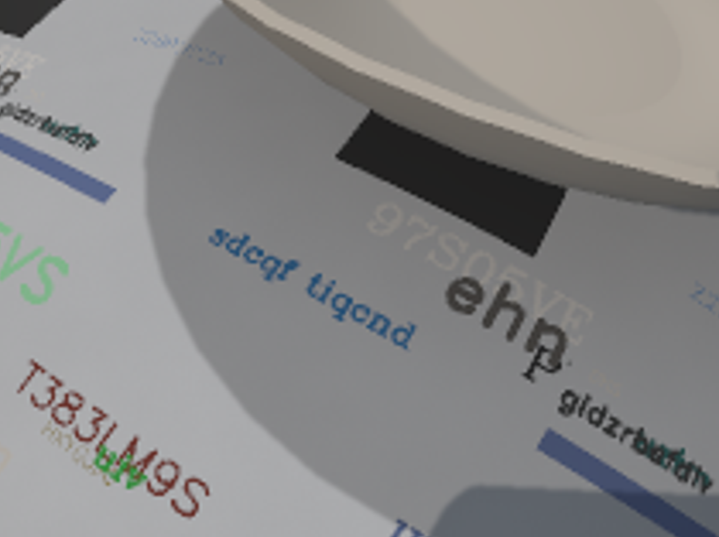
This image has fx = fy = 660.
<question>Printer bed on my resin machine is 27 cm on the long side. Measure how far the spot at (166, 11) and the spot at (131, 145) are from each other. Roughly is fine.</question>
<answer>5 cm</answer>
